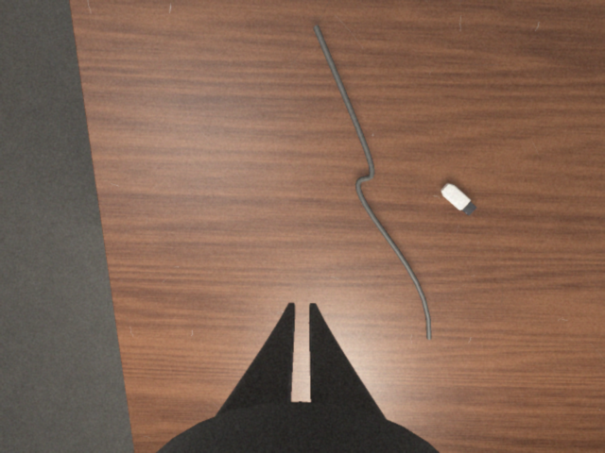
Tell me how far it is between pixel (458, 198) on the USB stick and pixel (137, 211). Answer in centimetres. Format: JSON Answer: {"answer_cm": 34.9}
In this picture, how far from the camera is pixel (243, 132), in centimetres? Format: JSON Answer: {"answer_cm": 30.8}
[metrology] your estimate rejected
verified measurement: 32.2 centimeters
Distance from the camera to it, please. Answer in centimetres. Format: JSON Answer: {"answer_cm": 32.2}
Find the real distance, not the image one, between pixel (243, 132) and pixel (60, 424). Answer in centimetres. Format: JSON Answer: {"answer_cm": 178.9}
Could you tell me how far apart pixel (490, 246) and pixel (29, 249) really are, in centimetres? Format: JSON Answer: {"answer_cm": 149.6}
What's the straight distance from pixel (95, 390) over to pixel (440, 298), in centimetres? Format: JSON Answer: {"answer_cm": 157.6}
